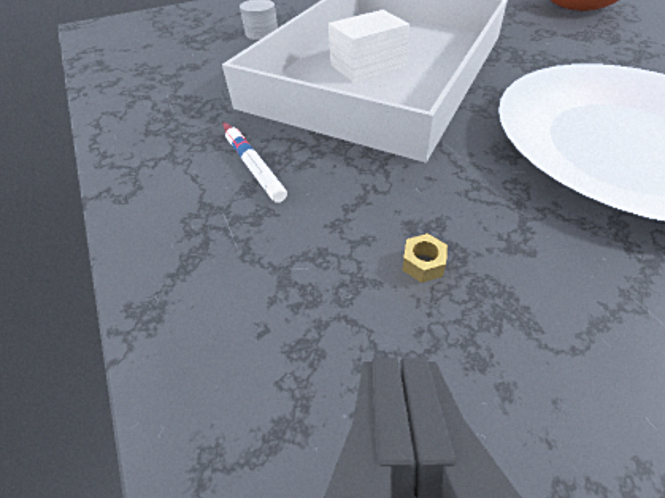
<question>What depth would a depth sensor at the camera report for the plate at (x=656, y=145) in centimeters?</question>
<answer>Around 31.7 cm</answer>
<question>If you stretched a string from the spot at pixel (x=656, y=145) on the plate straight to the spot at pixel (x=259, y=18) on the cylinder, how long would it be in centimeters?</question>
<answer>Around 43.7 cm</answer>
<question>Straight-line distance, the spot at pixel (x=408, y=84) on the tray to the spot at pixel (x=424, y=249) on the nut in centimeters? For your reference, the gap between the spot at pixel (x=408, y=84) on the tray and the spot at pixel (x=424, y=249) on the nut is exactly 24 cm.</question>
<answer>24 cm</answer>
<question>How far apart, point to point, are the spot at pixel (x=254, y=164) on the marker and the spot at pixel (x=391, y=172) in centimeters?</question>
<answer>Around 11.7 cm</answer>
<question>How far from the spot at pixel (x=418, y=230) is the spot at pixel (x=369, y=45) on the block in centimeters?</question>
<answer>Around 23.8 cm</answer>
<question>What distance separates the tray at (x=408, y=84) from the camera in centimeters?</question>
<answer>Around 43.4 cm</answer>
